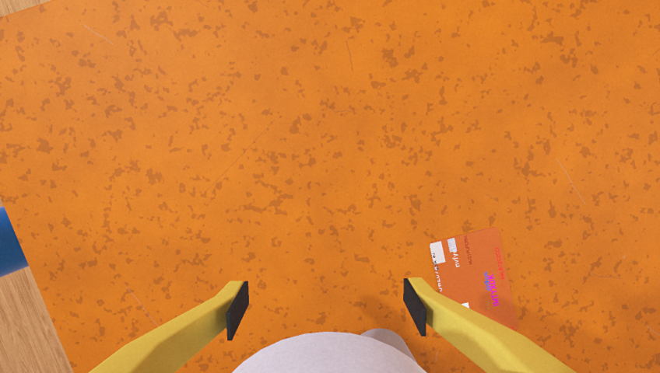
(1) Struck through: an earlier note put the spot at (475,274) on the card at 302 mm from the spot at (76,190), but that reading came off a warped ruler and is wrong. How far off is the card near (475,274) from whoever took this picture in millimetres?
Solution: 263 mm, roughly.
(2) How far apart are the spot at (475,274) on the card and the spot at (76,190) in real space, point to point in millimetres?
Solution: Approximately 310 mm.
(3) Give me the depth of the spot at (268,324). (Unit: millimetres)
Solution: 266 mm.
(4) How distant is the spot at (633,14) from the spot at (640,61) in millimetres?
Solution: I get 33 mm.
